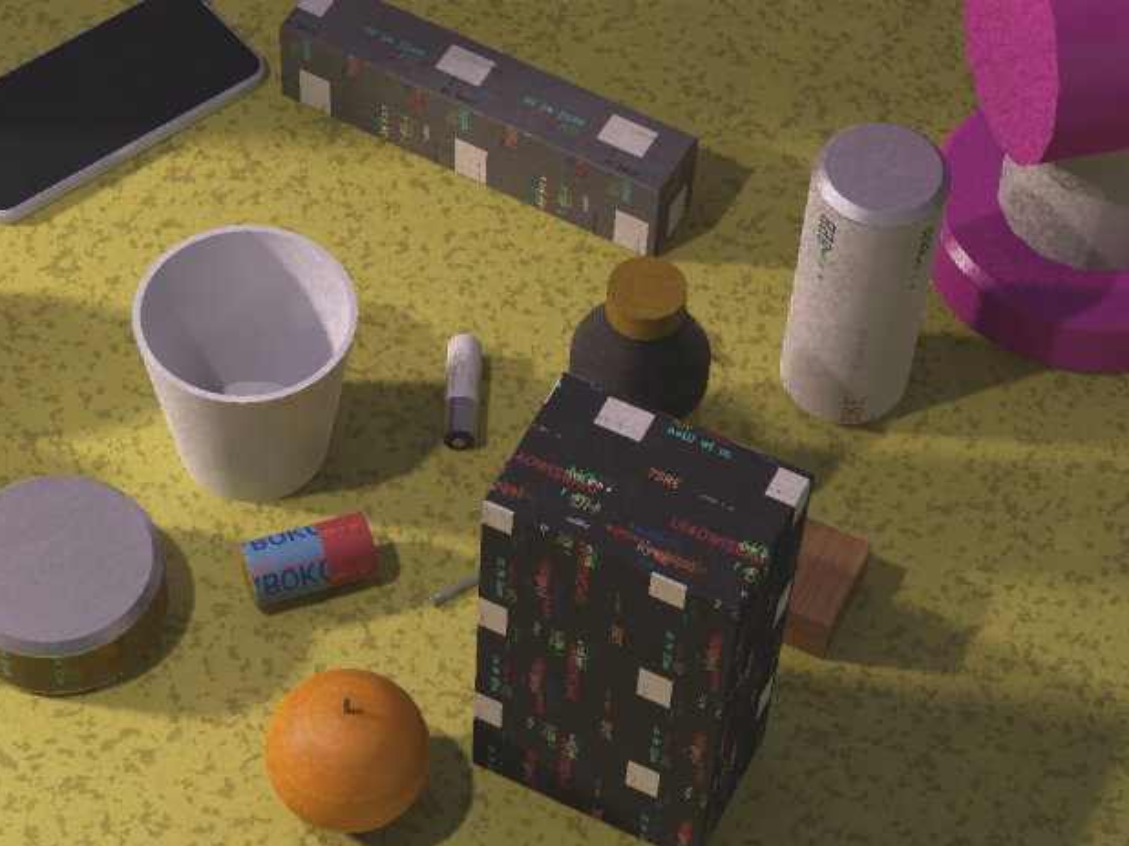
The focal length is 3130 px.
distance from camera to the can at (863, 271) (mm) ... 1210
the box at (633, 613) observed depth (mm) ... 1066
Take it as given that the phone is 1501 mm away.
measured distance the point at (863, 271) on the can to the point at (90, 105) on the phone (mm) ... 402
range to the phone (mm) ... 1501
